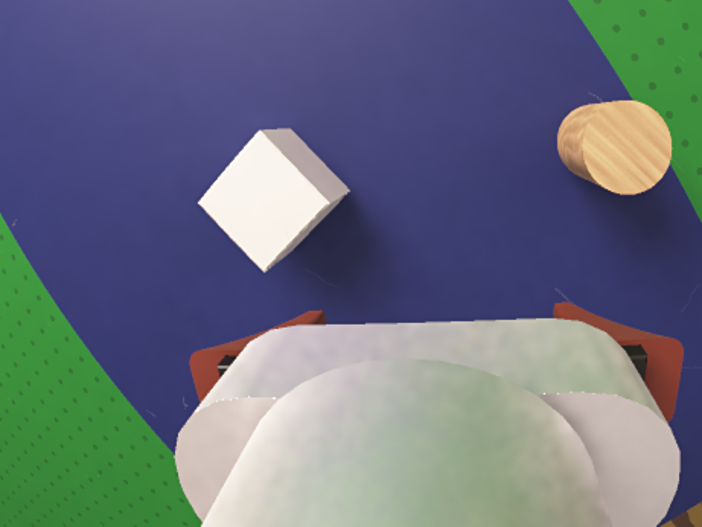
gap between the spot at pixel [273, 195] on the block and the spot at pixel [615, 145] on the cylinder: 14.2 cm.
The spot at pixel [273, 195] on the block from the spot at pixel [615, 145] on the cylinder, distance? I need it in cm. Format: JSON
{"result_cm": 14.2}
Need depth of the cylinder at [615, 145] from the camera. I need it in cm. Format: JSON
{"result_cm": 18.1}
